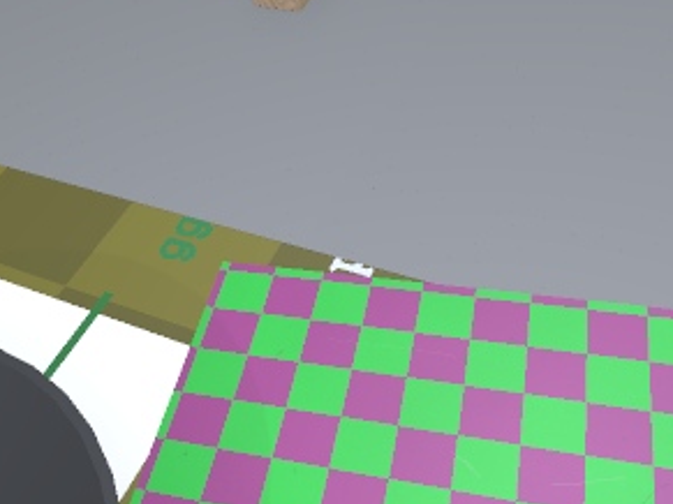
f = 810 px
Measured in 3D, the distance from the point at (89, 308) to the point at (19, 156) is 1.663 m.
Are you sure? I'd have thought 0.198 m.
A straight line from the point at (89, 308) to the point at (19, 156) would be 1.663 m long.
